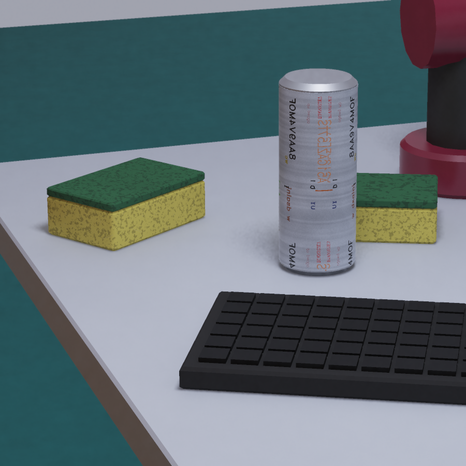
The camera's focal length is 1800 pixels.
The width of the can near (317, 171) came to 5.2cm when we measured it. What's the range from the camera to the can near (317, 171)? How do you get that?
True span ≈ 5.2 cm (given)
Edge pixels: (278, 172), (356, 172)
Apparent span = 356 - 278 = 78 px
Depth = focal length * true span / apparent span = 1800 * 5.2 / 78 = 120.0 cm
